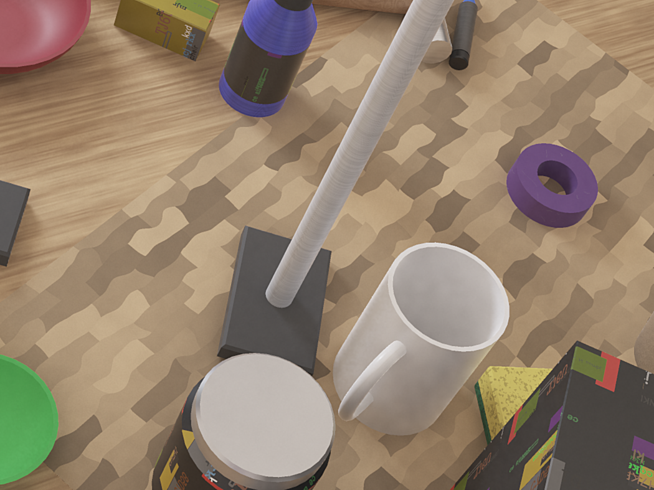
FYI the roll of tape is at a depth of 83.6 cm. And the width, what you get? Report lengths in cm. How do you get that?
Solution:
Distance = 83.6 cm (your figure)
Opposite edges: (515, 161), (588, 209)
Span in the image = √((588 - 515)² + (209 - 161)²) = 87 px
Focal length ≈ 1480 px
Physical span = distance · span in the image / focal length = 83.6 · 87 / 1480 = 4.9 cm
